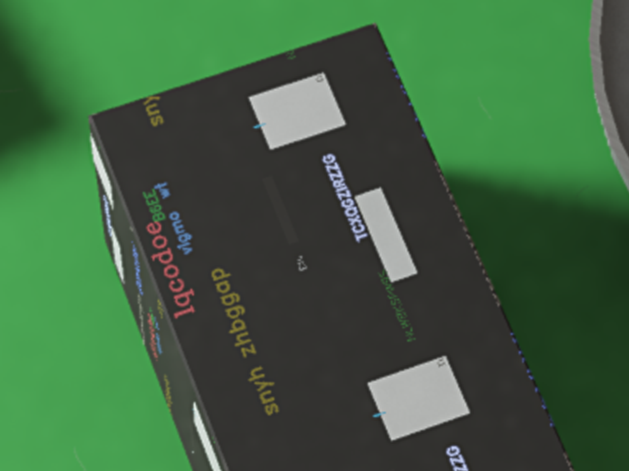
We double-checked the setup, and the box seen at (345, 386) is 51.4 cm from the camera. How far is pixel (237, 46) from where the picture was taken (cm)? Around 62.1 cm.
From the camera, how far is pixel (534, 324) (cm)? Around 59.2 cm.
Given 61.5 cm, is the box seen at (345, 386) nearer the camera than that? Yes.
